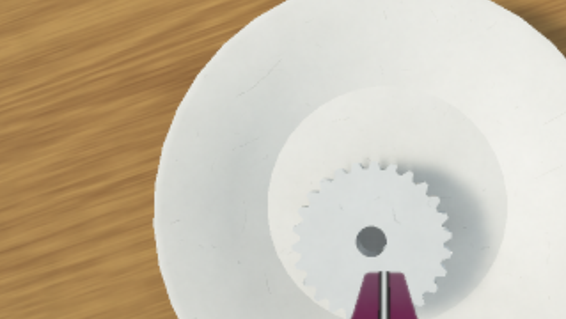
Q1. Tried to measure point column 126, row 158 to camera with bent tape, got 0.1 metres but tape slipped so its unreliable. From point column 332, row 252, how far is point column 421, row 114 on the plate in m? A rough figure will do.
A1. 0.06

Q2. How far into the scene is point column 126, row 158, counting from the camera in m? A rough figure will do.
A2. 0.2

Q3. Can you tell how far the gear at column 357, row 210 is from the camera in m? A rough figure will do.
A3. 0.16

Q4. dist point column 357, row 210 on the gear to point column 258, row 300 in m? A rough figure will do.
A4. 0.05

